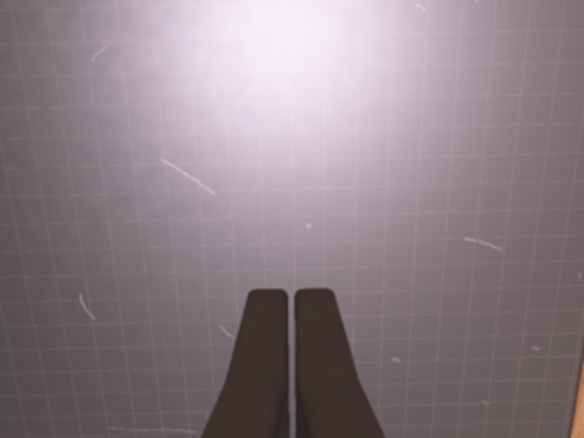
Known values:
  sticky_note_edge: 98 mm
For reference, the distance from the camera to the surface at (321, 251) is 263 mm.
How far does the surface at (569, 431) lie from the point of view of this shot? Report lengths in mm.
299
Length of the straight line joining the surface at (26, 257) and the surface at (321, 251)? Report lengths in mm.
85
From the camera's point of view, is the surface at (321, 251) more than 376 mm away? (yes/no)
no
